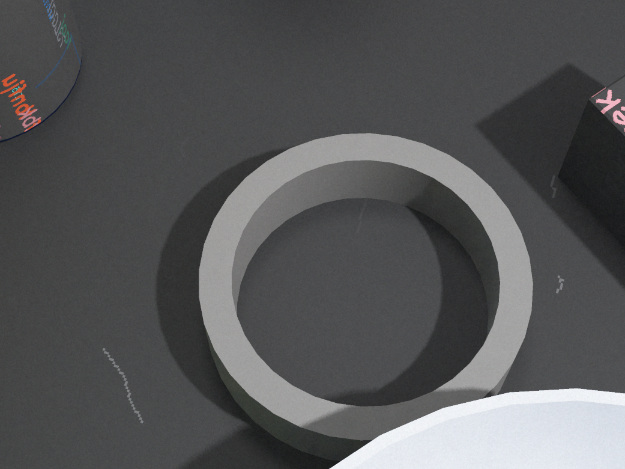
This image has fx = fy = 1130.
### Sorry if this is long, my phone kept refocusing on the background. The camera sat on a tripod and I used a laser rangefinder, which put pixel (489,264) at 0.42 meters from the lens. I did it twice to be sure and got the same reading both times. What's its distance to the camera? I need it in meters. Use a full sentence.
In camera coordinates, pixel (489,264) has a depth of 0.42 meters.

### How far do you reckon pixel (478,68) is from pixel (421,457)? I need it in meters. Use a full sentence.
Measured point to point, pixel (478,68) and pixel (421,457) are 0.198 meters apart.

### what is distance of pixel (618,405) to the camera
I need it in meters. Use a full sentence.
The depth of pixel (618,405) is 0.338 meters.

